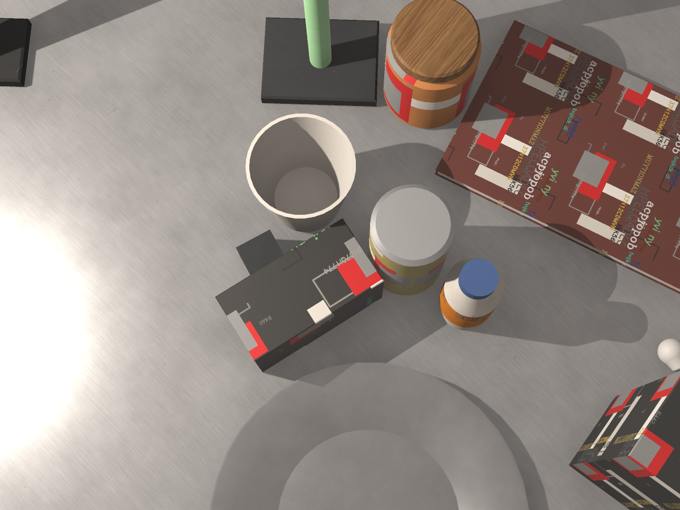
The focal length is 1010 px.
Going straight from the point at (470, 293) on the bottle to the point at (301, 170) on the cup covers 0.219m.
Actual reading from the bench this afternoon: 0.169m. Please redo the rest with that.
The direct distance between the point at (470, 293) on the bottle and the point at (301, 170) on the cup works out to 0.169m.
